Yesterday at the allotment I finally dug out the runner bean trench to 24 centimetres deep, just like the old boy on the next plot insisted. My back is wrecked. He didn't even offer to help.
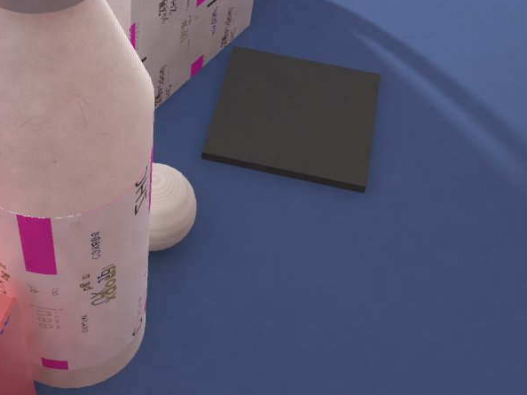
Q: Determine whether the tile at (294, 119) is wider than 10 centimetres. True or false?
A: False
